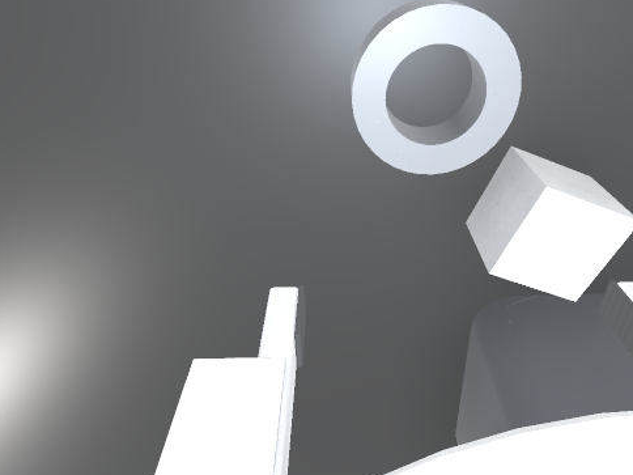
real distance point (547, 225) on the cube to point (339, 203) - 8 centimetres.
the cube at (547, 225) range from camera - 15 centimetres.
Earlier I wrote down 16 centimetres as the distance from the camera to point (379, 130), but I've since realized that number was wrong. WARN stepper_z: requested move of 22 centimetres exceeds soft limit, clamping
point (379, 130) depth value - 15 centimetres.
